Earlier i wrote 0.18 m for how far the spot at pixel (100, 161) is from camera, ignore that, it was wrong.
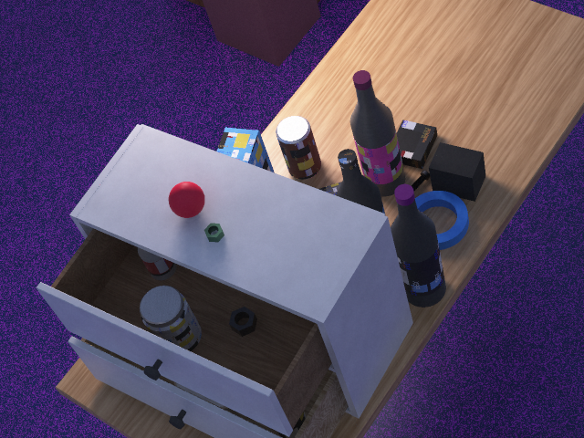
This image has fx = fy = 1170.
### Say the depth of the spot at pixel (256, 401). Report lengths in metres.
approximately 1.7 m

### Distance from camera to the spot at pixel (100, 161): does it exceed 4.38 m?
no

